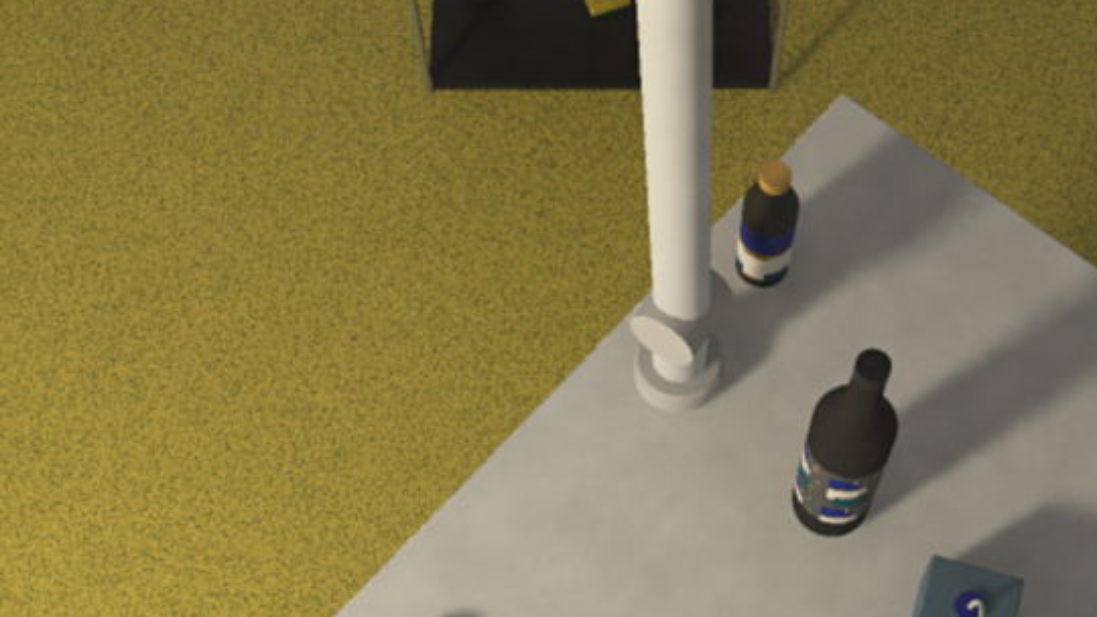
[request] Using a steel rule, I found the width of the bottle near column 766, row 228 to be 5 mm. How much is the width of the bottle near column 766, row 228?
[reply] 5 mm can't be right. It looks like about 5 centimeters.
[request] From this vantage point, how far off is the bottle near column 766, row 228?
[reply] 156 centimeters
